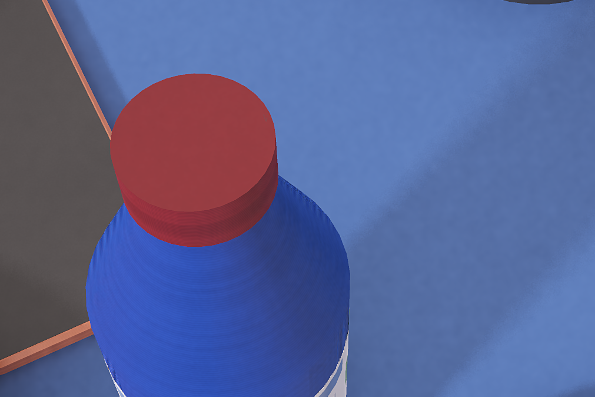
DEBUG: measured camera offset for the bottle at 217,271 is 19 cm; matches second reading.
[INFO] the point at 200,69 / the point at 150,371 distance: 19 cm
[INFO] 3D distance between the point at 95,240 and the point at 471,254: 11 cm
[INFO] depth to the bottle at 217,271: 19 cm
